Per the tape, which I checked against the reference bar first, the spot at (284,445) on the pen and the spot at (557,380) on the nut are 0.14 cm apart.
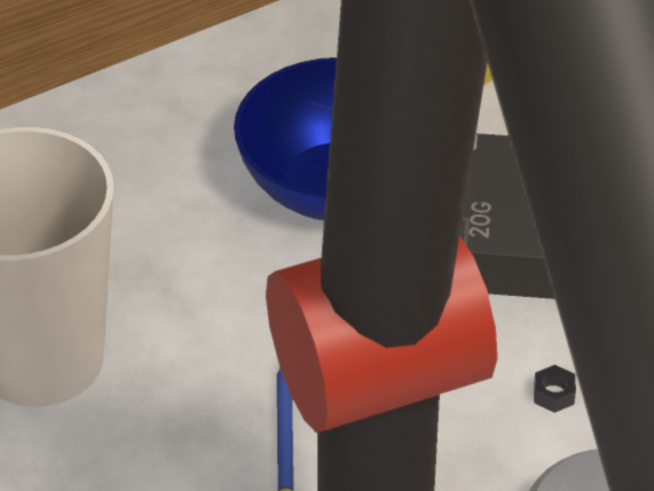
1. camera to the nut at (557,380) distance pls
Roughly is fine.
about 1.04 m
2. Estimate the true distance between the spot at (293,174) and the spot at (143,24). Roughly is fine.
about 1.31 m
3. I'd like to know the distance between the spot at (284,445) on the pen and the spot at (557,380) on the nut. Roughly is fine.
About 0.14 m, going by the photo. Is 0.14 cm a typo?
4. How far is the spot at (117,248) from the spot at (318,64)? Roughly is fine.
about 0.15 m
